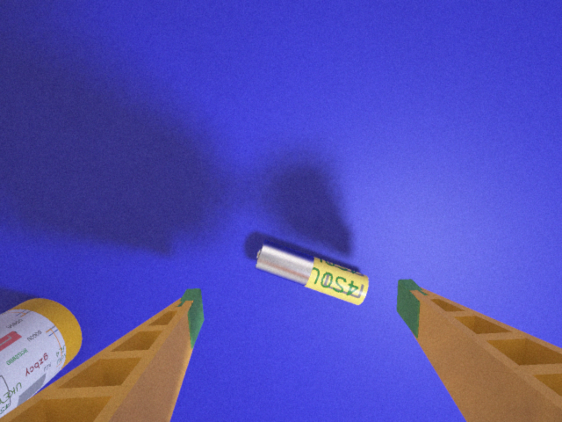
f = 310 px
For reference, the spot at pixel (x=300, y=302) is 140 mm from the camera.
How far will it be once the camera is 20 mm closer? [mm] 120 mm.
